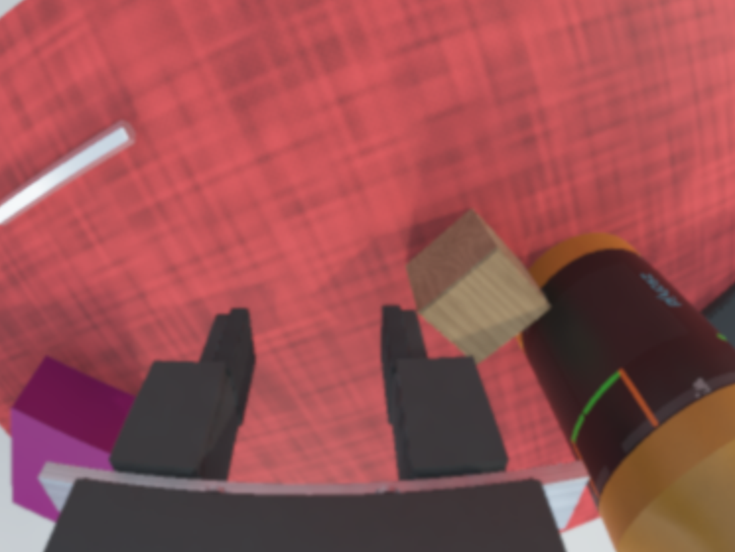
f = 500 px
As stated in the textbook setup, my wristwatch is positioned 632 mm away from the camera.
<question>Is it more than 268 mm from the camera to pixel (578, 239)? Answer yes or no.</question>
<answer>No.</answer>
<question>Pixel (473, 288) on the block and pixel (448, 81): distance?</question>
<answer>About 72 mm.</answer>
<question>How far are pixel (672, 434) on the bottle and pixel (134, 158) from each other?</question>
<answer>About 198 mm.</answer>
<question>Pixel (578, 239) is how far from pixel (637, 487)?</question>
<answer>About 111 mm.</answer>
